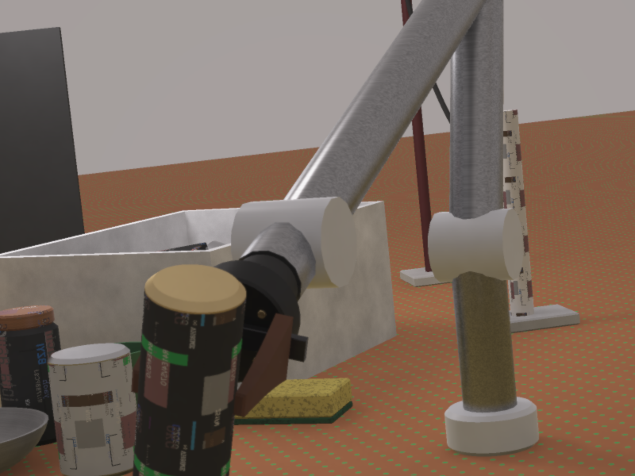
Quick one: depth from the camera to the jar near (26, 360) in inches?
I'd estimate 55.6 in.
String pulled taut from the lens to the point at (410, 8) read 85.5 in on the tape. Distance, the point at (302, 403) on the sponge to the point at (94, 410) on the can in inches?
It comes to 8.9 in.
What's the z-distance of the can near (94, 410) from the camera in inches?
Depth: 50 in.
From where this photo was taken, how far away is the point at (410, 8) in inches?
The depth is 85.5 in.
